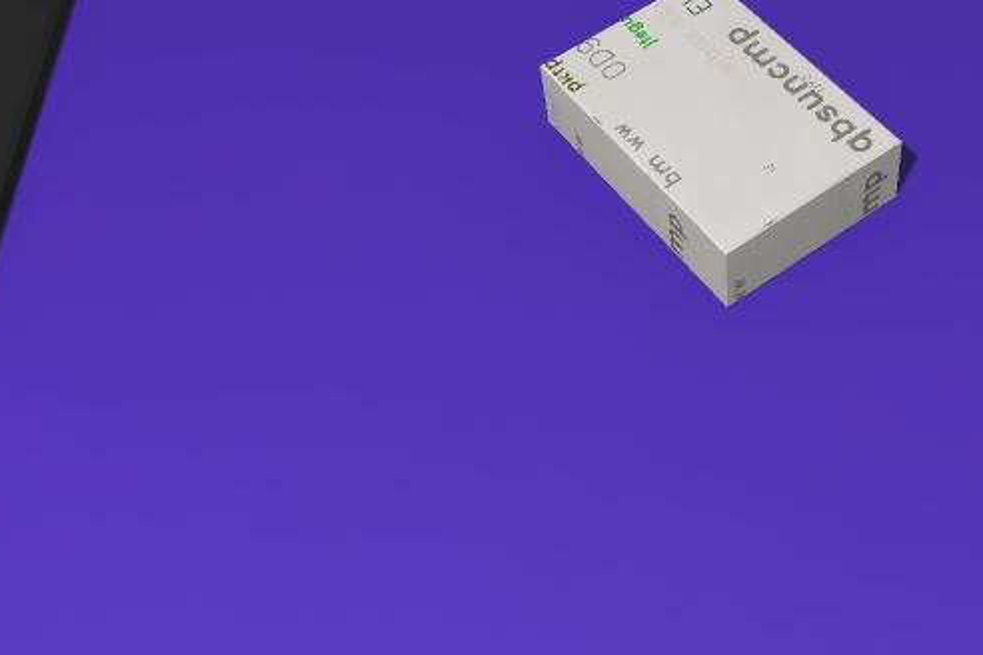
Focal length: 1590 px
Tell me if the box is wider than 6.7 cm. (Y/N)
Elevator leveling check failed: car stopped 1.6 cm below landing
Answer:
Y.
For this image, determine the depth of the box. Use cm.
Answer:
Somewhere near 47 cm.
